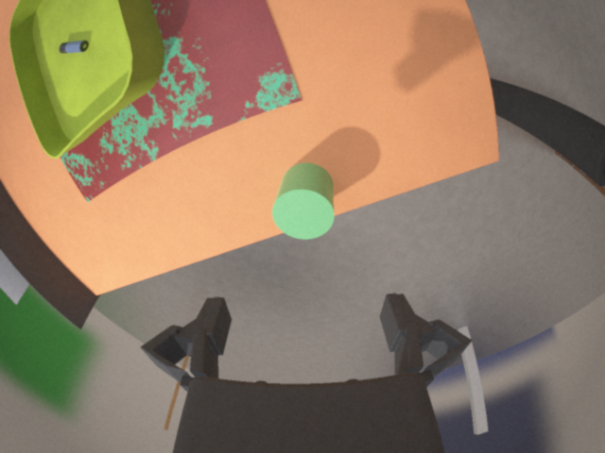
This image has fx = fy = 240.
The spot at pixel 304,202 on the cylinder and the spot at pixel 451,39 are 19.3 cm apart.
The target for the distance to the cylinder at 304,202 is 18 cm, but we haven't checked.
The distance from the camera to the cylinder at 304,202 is 18.6 cm.
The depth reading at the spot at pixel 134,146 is 21.1 cm.
